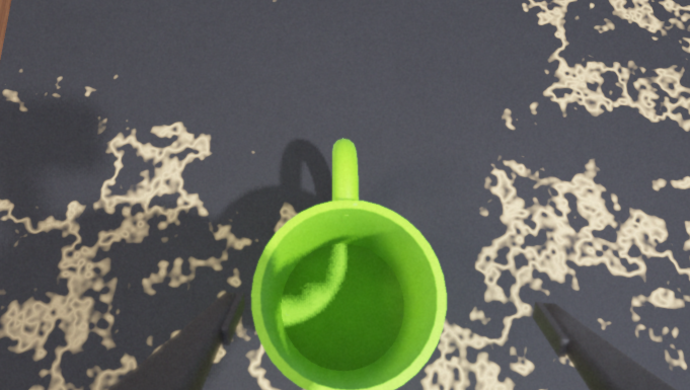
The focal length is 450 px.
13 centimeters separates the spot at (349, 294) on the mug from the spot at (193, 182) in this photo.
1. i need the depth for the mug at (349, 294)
approx. 28.1 centimeters
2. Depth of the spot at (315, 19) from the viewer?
approx. 34.5 centimeters
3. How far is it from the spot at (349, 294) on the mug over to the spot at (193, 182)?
13 centimeters
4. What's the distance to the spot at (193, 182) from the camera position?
approx. 30.4 centimeters
